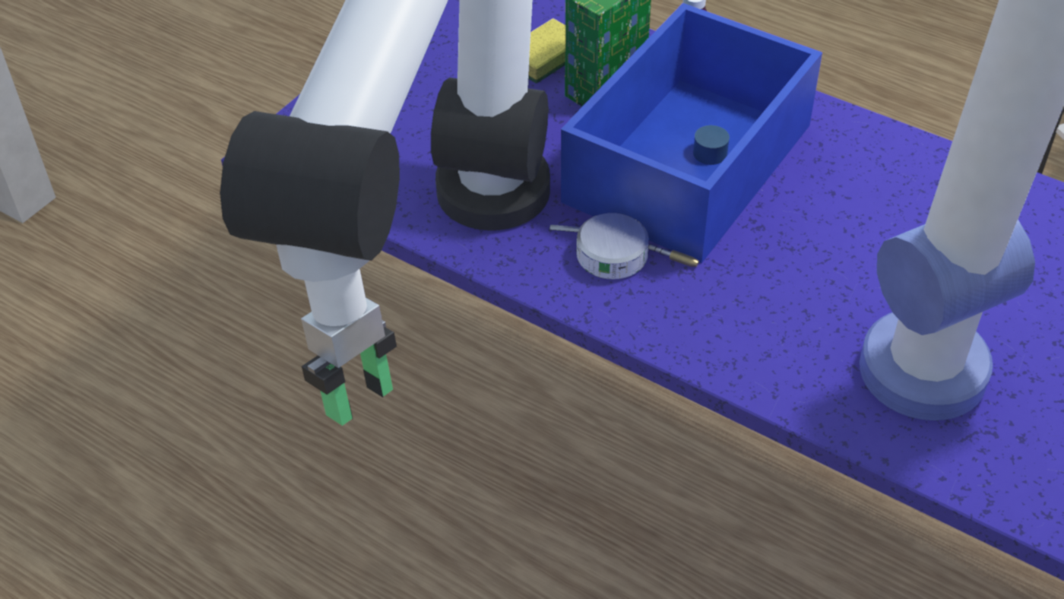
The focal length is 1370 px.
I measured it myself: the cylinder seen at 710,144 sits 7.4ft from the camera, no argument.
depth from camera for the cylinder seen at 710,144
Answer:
7.4ft
